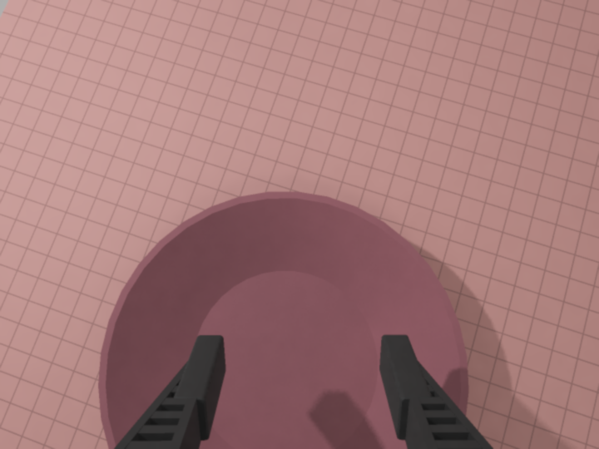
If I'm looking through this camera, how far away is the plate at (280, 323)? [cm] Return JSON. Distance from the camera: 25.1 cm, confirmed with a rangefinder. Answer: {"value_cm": 25.1}
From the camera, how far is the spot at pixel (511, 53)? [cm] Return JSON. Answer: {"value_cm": 27.9}
